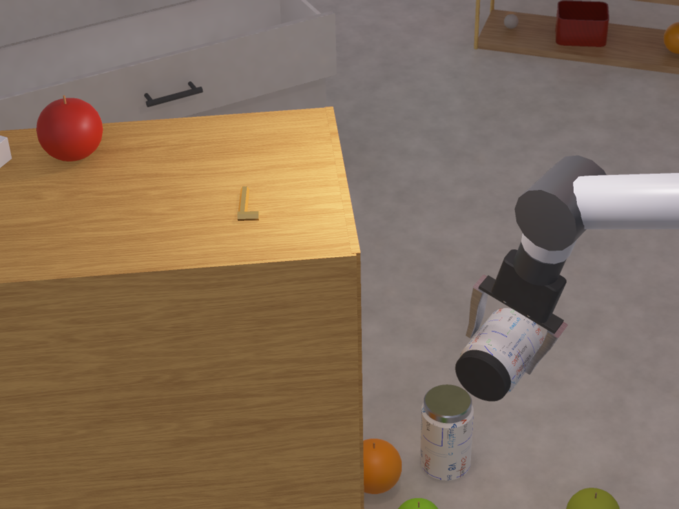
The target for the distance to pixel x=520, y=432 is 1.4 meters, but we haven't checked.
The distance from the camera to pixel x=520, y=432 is 2.1 meters.
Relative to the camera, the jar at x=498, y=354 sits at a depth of 1.6 meters.
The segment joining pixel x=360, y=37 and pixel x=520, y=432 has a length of 1.4 meters.
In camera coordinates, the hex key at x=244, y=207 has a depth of 1.4 meters.
